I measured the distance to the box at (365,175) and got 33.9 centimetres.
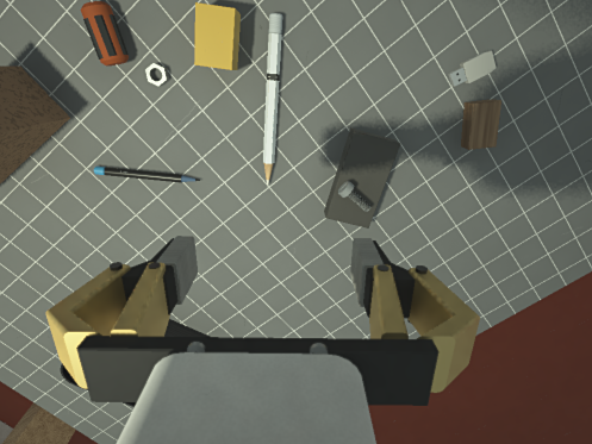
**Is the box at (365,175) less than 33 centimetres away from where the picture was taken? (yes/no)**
No

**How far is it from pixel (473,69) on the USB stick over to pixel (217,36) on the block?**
22.7 centimetres

